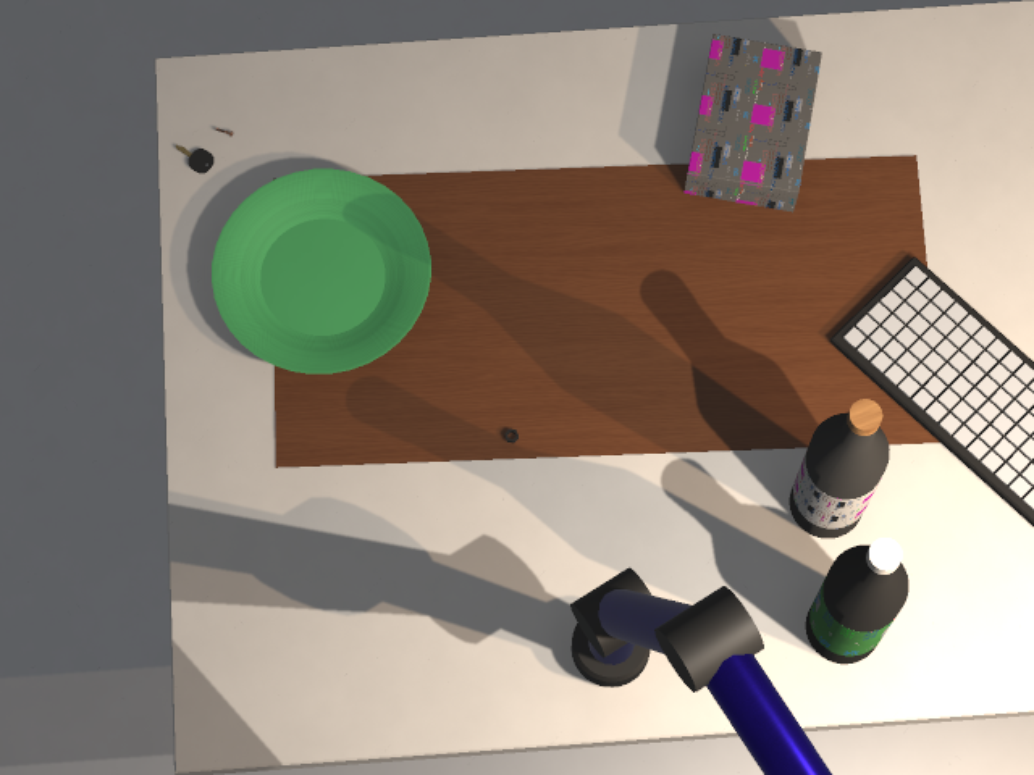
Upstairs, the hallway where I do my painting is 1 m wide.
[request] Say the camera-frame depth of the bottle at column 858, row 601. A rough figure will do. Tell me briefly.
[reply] About 2.2 m from the camera.
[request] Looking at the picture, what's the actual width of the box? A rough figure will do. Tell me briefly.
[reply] Maybe 0.1 m.
